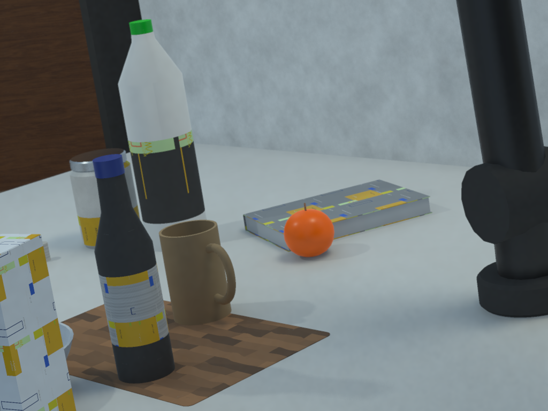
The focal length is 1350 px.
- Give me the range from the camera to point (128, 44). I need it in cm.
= 286
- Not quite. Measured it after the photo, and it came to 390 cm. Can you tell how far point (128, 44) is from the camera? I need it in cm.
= 390
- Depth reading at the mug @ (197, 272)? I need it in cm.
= 206
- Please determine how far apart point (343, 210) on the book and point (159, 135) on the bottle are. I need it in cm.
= 36
